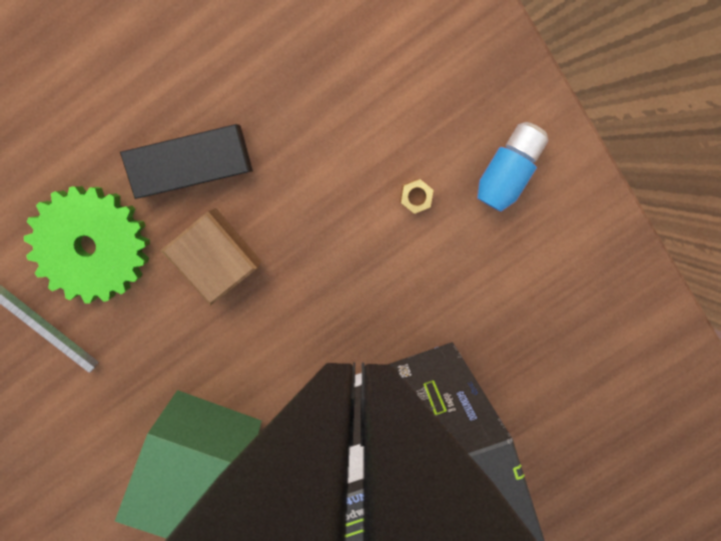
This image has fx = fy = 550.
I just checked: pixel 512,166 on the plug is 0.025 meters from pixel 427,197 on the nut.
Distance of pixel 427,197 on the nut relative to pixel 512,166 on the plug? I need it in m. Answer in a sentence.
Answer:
A string stretched from pixel 512,166 on the plug to pixel 427,197 on the nut would measure 0.025 meters.
